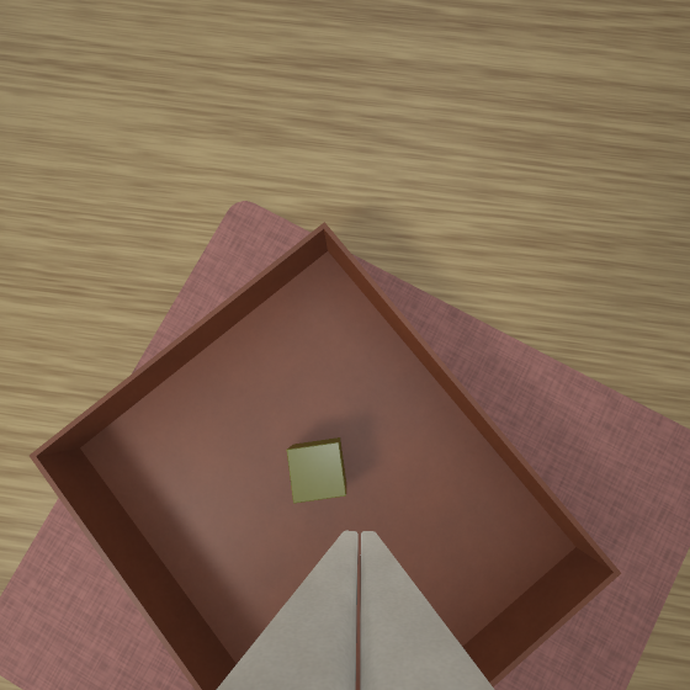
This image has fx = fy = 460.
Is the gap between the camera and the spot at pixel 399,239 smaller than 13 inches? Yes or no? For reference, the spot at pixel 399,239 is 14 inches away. No.
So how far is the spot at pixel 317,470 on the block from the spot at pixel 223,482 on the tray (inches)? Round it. 3
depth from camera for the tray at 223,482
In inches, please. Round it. 13
